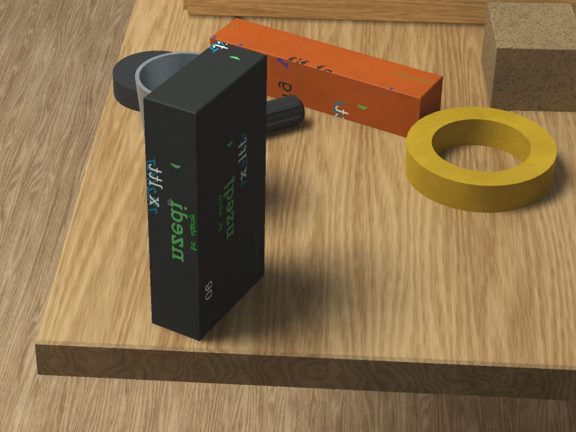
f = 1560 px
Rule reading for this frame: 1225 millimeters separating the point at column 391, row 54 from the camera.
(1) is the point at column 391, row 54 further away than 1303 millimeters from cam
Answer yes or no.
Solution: no
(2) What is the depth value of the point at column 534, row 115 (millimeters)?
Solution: 1151
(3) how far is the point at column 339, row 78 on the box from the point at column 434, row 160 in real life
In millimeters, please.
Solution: 111
